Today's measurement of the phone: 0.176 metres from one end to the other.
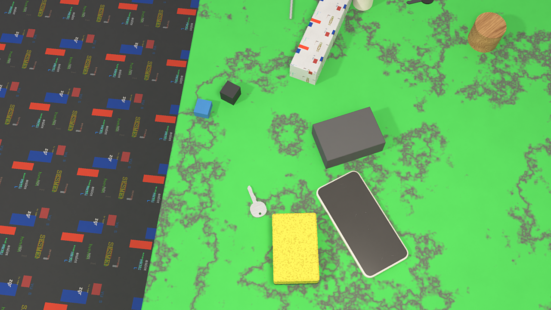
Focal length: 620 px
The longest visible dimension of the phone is 0.176 metres.
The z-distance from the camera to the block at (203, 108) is 1.117 metres.
